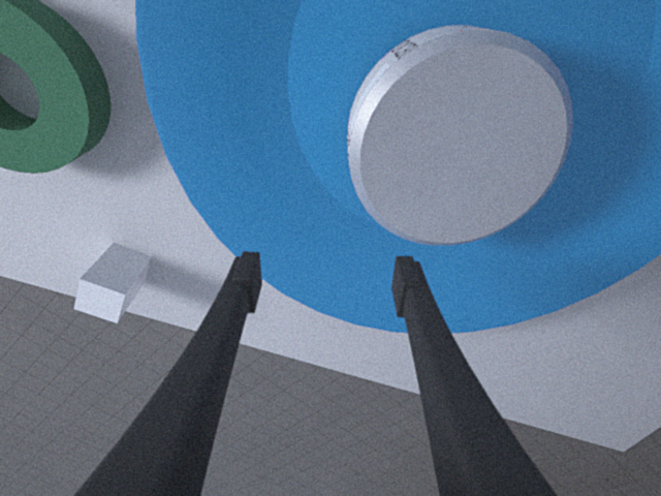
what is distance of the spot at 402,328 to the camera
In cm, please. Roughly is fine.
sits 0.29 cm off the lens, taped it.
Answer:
It looks closer to 22 cm, so I'd double-check that 0.29 cm.
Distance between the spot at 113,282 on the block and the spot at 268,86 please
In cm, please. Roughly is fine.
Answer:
12 cm
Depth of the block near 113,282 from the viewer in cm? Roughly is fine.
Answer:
20 cm
